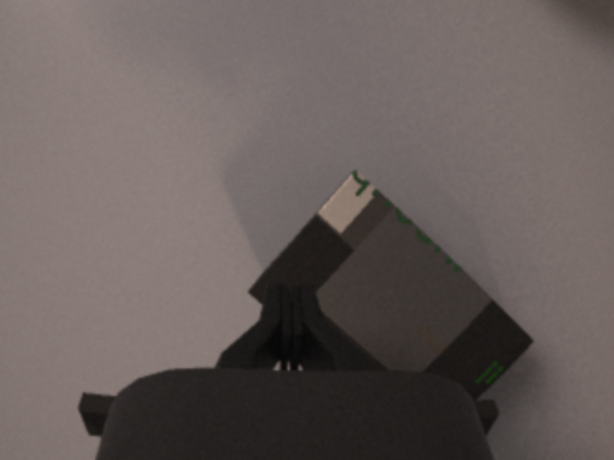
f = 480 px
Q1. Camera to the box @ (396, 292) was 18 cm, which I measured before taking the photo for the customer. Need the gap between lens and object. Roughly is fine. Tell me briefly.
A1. The box @ (396, 292) has a depth from the camera of 18 cm.

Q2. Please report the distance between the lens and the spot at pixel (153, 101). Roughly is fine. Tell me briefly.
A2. The spot at pixel (153, 101) is at a depth of 22 cm.

